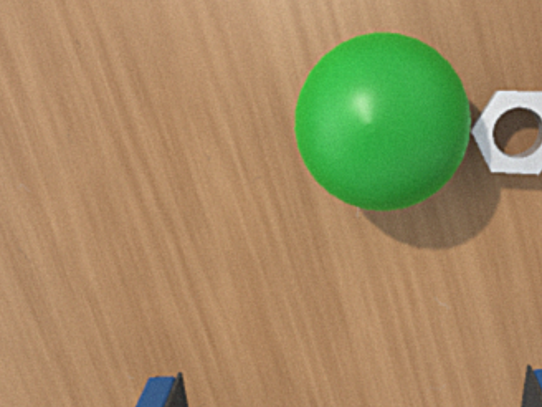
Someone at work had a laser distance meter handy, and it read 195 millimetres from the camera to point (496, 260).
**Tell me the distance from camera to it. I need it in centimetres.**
19.5 centimeters

